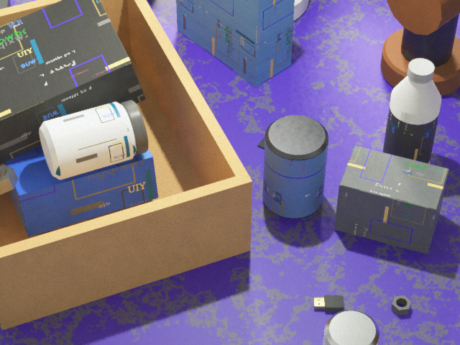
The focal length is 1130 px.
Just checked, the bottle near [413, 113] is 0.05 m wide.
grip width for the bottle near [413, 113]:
0.05 m
